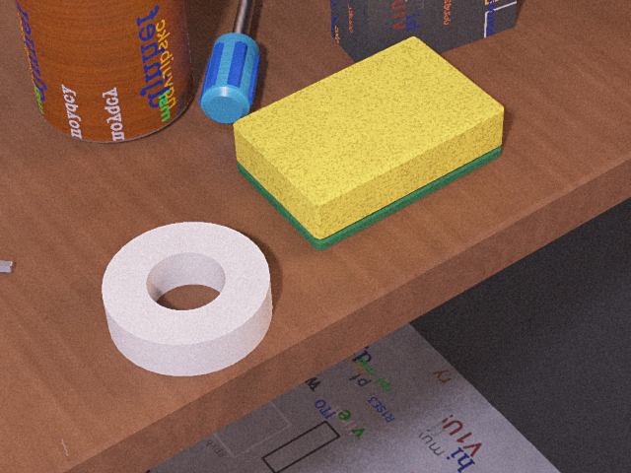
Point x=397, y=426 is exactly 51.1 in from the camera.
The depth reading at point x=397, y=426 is 51.1 in.
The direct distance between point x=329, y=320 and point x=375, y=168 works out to 2.2 in.
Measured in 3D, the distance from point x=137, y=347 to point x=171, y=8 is 5.1 in.
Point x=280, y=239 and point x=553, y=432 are 29.1 in apart.
